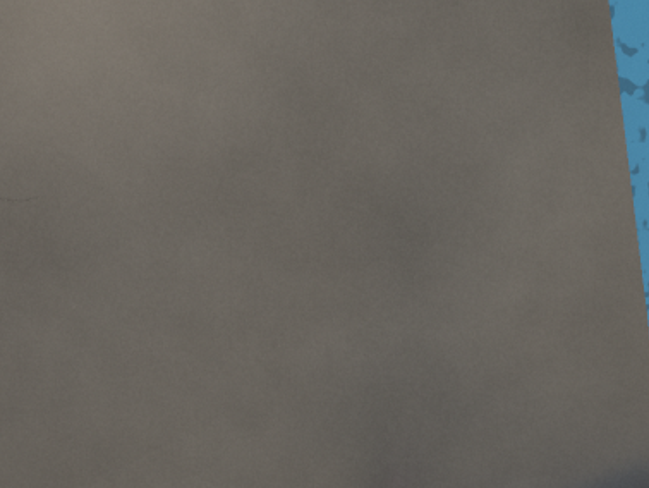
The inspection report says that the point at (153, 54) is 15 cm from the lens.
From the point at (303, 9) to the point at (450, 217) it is 5 cm.
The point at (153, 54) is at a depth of 15 cm.
